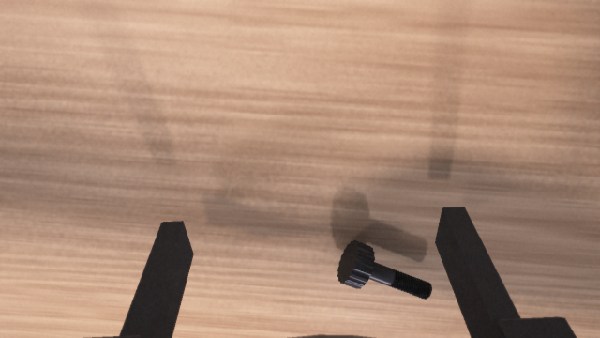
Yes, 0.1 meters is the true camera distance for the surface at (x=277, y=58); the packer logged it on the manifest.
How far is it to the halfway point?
0.05 meters.
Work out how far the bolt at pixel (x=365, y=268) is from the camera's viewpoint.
0.12 meters.
